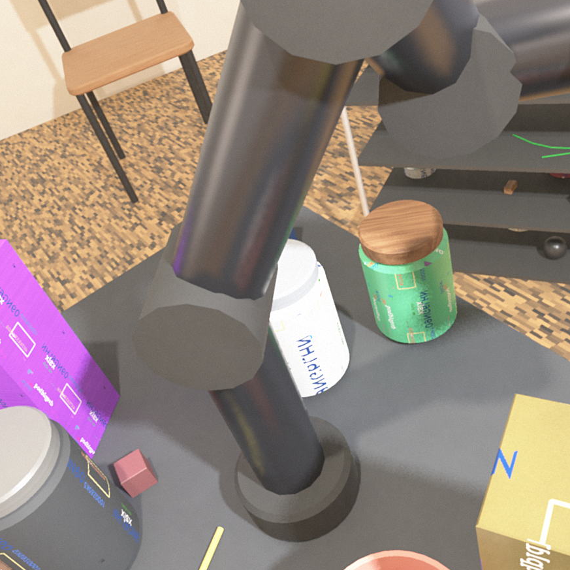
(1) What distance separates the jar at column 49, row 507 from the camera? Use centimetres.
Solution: 39.2 cm, roughly.
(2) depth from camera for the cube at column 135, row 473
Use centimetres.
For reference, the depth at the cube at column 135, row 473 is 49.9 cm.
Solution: No need to estimate: it's 49.9 cm.
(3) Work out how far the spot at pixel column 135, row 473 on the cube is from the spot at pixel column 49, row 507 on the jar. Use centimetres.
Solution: 11 cm
